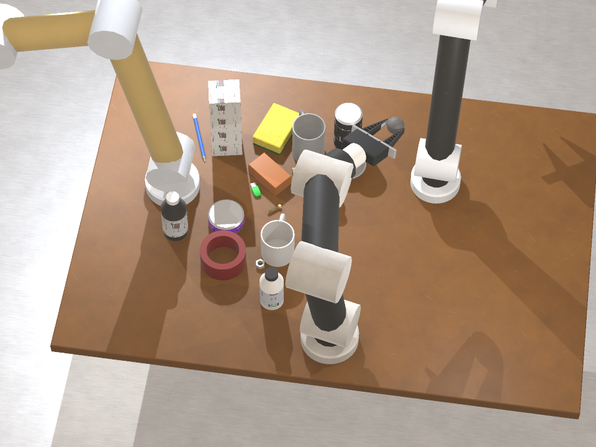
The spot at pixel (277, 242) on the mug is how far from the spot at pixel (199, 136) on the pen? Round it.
0.4 m.

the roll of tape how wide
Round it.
0.1 m.

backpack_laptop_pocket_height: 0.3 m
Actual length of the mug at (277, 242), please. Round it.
0.1 m.

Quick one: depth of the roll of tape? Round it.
4.4 m.

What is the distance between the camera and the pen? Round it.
4.5 m.

